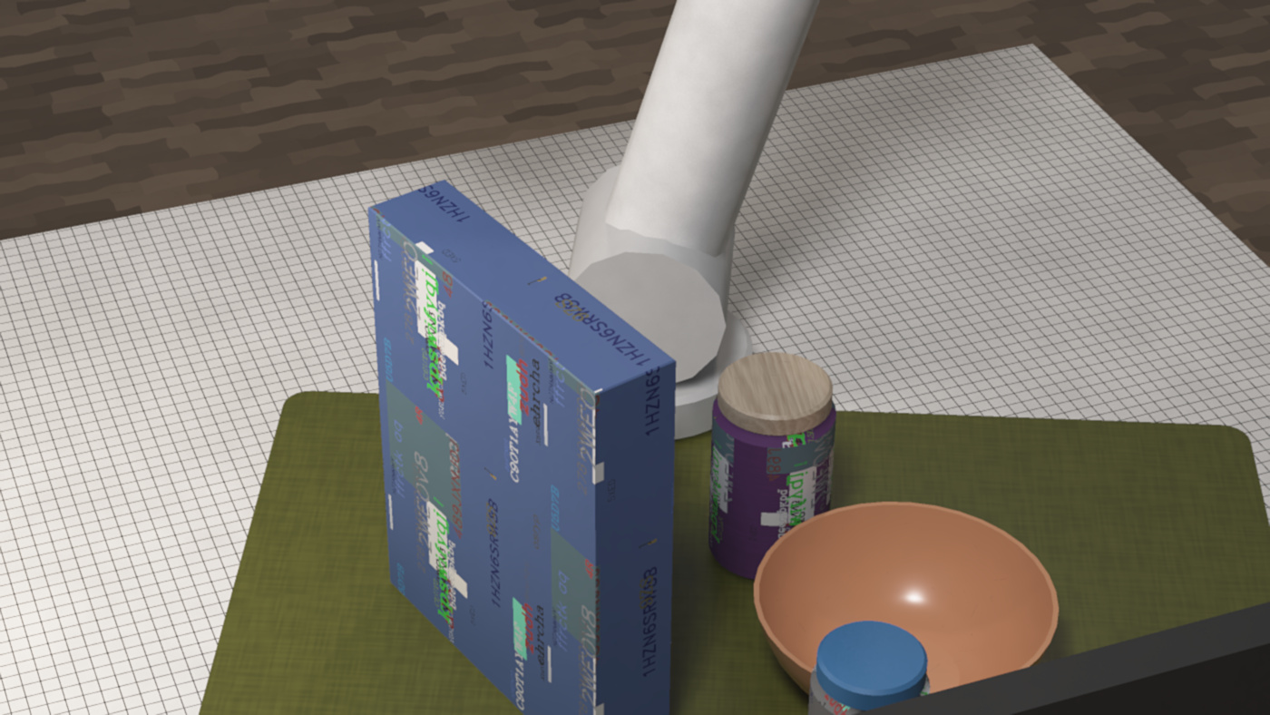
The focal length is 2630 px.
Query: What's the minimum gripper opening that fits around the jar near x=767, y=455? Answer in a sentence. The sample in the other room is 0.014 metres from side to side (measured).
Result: It measures about 0.07 metres.
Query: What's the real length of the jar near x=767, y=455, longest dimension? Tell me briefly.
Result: Somewhere around 0.12 metres.
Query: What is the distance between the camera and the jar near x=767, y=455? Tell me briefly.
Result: 1.54 metres.
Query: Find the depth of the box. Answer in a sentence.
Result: The camera is 1.4 metres from the box.
